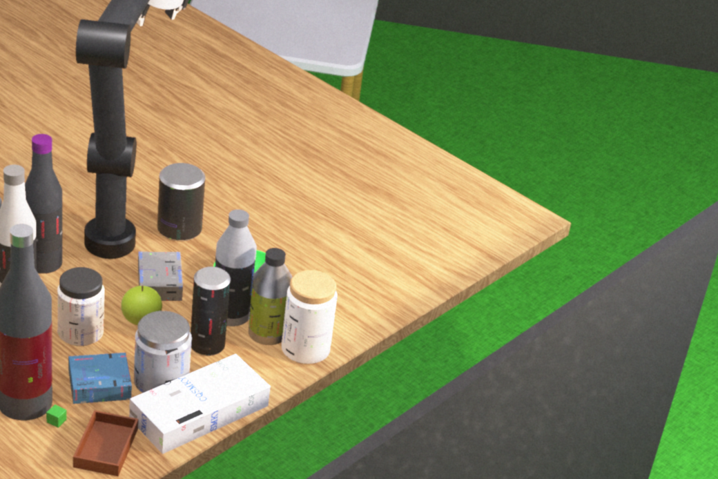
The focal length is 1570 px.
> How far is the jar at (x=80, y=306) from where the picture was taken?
2.28 m
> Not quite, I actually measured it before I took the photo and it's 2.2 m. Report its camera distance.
2.2 m
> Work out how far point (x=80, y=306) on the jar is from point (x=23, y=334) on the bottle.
0.18 m
